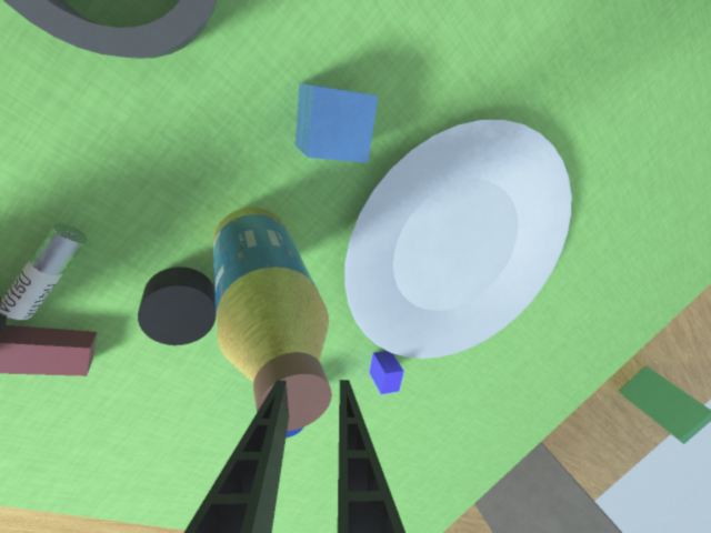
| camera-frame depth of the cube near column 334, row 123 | 22 centimetres |
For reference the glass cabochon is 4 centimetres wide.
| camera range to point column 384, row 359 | 37 centimetres |
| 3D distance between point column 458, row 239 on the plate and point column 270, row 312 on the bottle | 22 centimetres |
